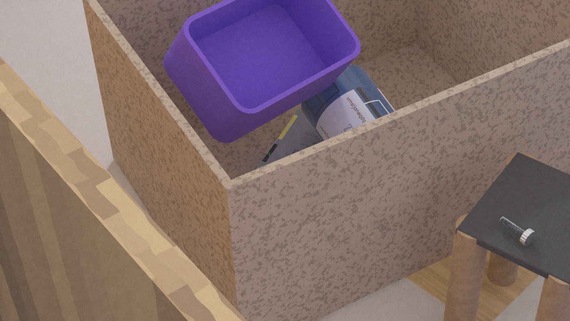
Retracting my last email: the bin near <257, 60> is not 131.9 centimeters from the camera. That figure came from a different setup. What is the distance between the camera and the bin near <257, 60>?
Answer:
103.2 centimeters
